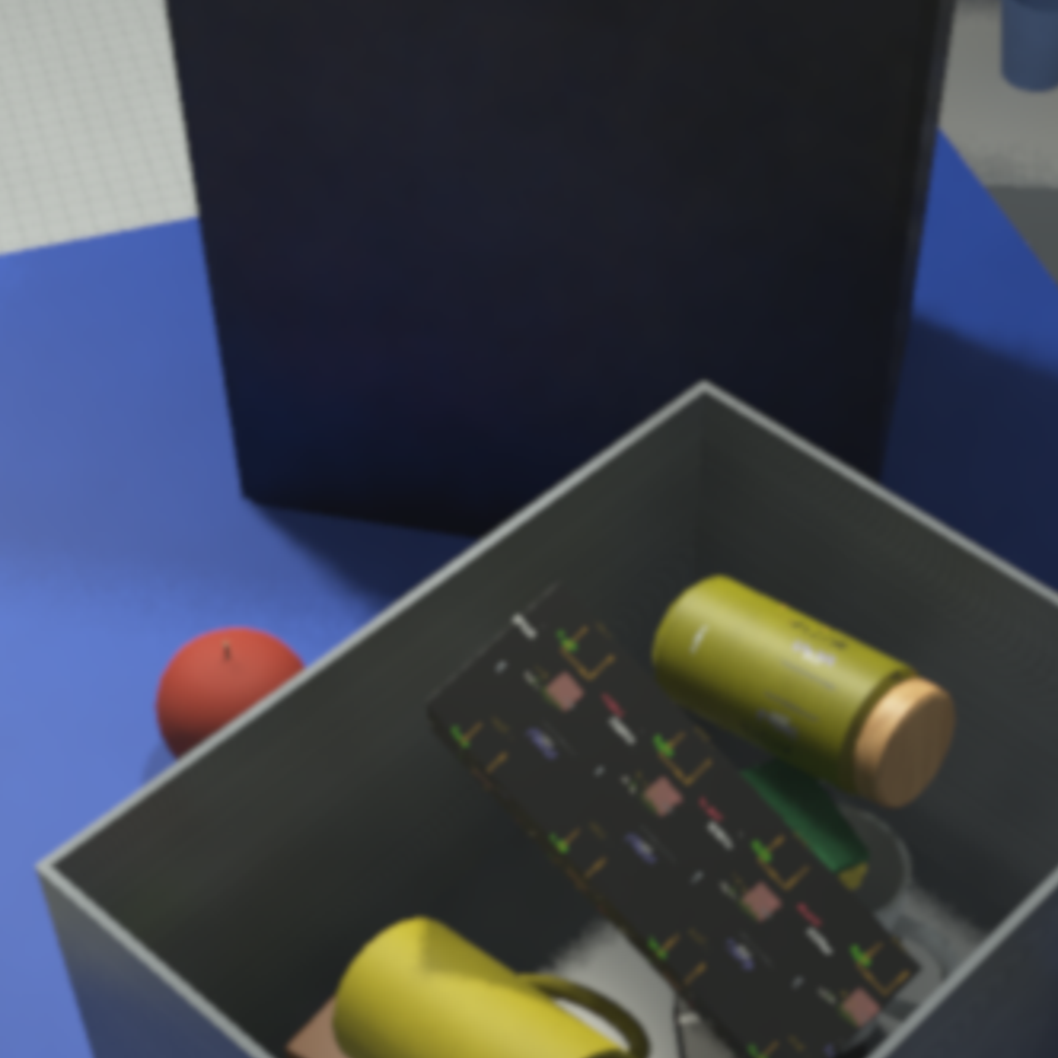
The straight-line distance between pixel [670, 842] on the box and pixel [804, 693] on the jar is 11.4 centimeters.
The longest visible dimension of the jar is 13.7 centimeters.
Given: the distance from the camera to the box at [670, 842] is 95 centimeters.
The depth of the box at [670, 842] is 95 centimeters.
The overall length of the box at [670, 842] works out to 22.5 centimeters.
